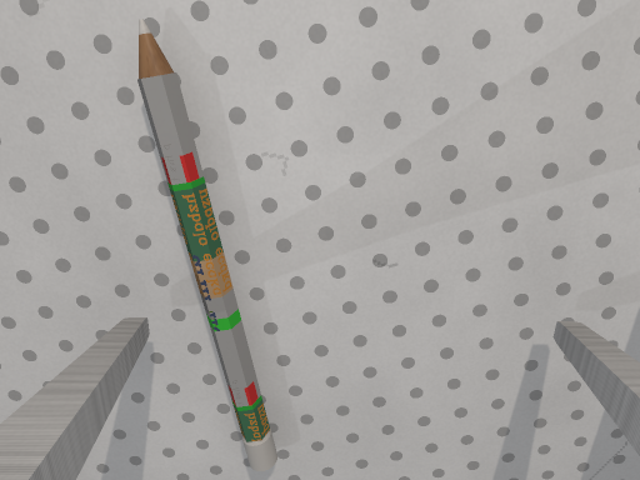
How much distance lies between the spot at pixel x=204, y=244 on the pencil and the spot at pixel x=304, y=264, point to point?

2.4 cm

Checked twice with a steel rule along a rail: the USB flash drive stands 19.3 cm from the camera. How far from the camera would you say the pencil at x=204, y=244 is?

9.9 cm

